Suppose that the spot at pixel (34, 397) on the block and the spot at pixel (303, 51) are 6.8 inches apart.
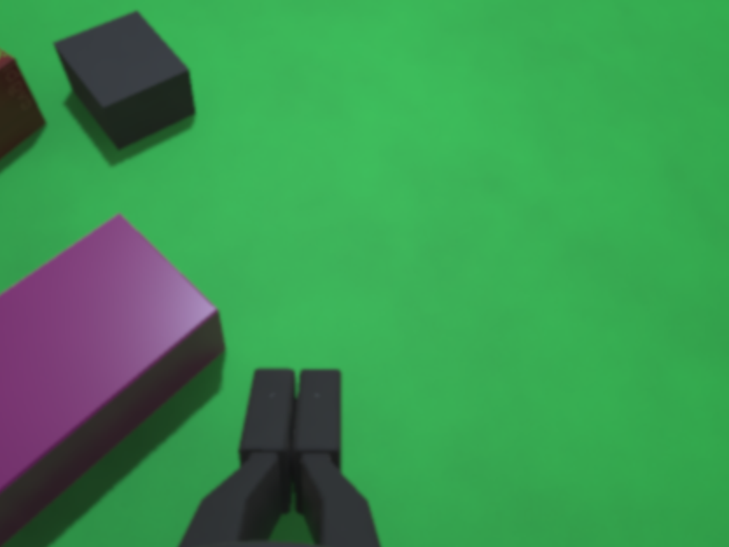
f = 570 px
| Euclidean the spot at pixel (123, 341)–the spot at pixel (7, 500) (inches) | 1.7 |
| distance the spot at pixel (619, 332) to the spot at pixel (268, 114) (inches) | 6 |
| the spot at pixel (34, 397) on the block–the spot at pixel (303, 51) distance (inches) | 6.8 |
